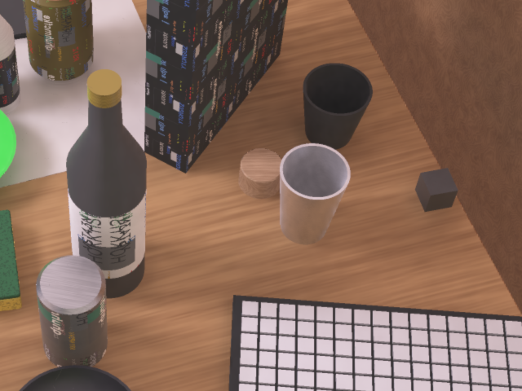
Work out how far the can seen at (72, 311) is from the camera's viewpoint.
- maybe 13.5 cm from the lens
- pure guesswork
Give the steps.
Real span ≈ 6.4 cm
Edge pixels: (39, 312), (106, 309)
Span in pixels = sqrt((106 - 39)^2 + (312 - 309)^2) = 67 px
Focal length ≈ 1220 px
Depth = focal length * real span / span in pixels = 1220 * 6.4 / 67 = 116.5 cm
